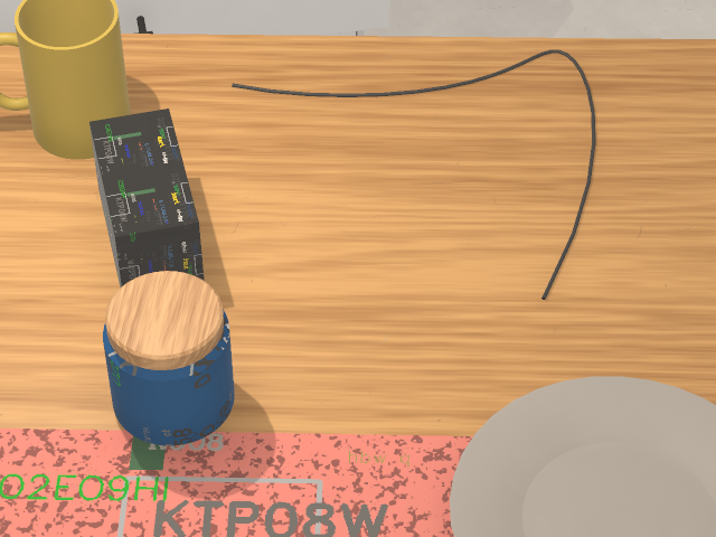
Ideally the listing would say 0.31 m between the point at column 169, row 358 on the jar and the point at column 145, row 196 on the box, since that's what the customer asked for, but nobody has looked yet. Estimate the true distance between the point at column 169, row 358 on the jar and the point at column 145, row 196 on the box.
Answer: roughly 0.17 m
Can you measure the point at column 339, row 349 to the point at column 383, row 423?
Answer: Looks like 0.07 m.
